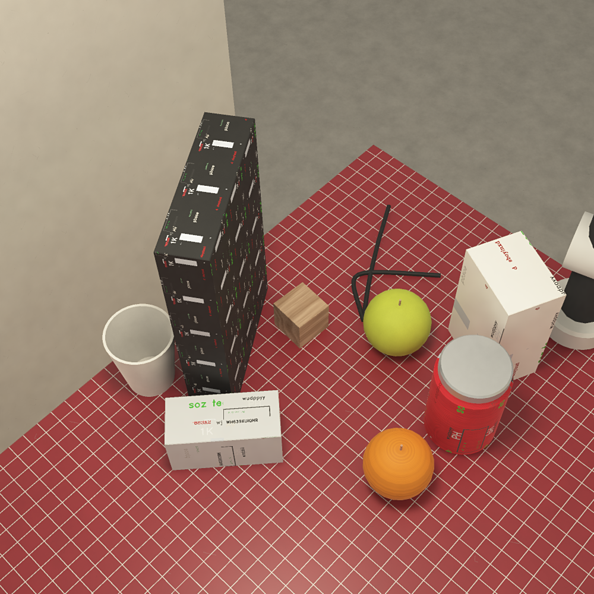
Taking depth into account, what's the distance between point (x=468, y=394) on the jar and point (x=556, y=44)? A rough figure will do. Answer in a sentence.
The Euclidean distance from point (x=468, y=394) on the jar to point (x=556, y=44) measures 2.22 m.
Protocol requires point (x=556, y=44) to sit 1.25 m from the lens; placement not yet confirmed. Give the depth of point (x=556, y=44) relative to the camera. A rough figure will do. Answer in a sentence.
Along the camera's viewing axis, point (x=556, y=44) is 2.84 m out.
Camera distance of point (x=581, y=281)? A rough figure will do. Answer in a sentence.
Point (x=581, y=281) is at a depth of 1.04 m.
